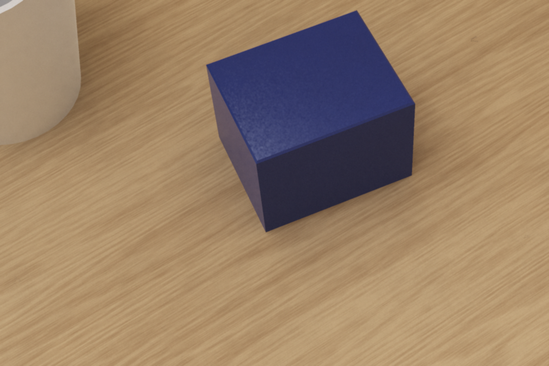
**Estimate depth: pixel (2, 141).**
Looks like 52.3cm.

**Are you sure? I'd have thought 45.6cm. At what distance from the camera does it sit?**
It's about 52.3cm away.

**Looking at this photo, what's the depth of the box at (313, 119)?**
45.9cm.

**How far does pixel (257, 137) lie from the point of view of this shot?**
Somewhere near 45.6cm.

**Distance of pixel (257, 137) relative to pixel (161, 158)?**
Looks like 7.4cm.

